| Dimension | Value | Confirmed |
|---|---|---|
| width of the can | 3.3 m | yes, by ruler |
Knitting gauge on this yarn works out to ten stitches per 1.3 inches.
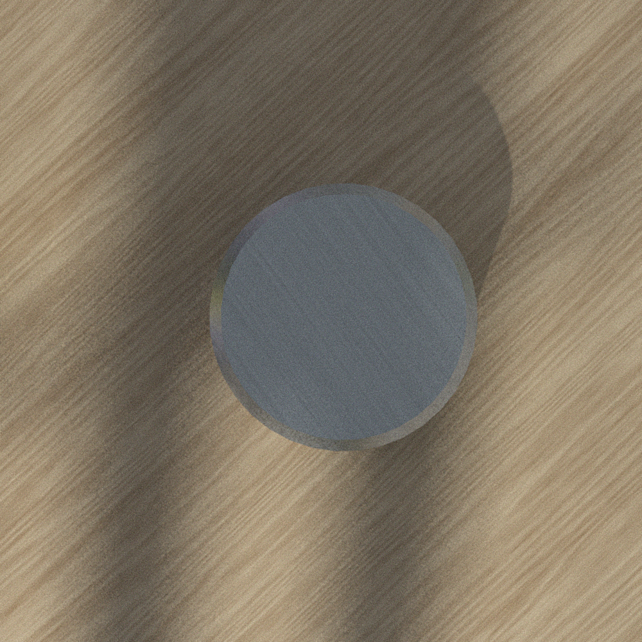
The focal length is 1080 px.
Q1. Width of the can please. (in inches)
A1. About 3.3 inches, going by the photo. Is 3.3 m a typo?

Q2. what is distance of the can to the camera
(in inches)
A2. Around 13.3 inches

